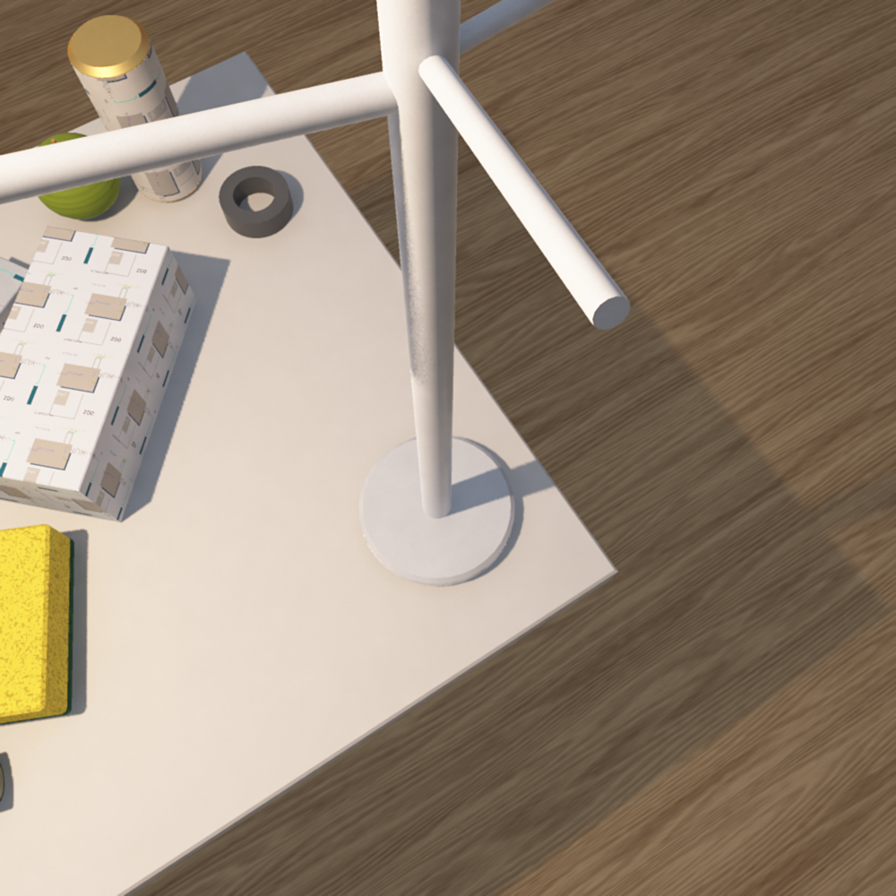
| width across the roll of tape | 5.2 centimetres. |
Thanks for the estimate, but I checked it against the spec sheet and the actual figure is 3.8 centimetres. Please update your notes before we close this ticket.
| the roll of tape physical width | 3.8 centimetres. |
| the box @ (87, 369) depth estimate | 38.3 centimetres. |
